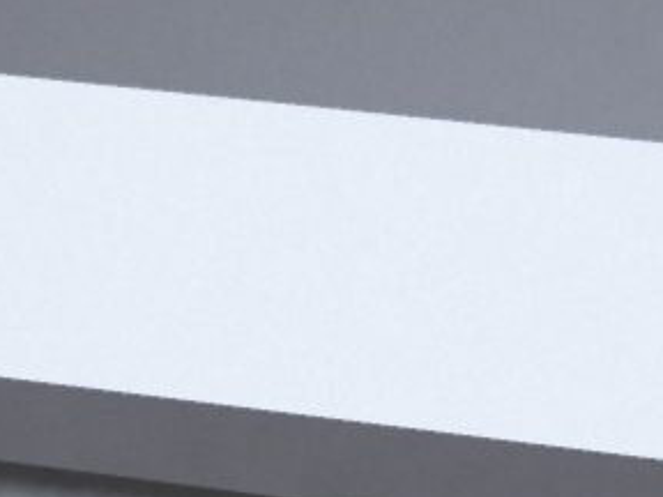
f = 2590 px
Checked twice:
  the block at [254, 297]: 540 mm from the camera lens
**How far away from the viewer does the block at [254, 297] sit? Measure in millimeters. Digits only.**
540

